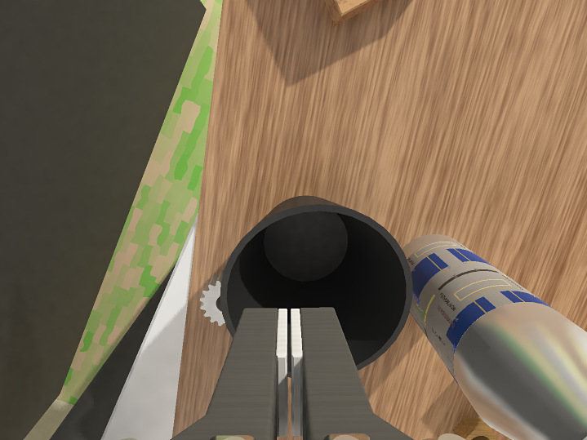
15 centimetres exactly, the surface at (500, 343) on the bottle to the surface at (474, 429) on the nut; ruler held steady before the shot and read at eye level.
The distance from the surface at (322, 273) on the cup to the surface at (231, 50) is 12 centimetres.
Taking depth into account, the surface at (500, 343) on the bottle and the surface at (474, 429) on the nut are 15 centimetres apart.
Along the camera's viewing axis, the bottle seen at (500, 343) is 12 centimetres out.
